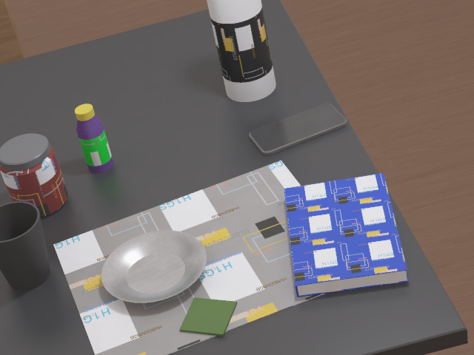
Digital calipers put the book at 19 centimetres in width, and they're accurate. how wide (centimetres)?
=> 19 centimetres
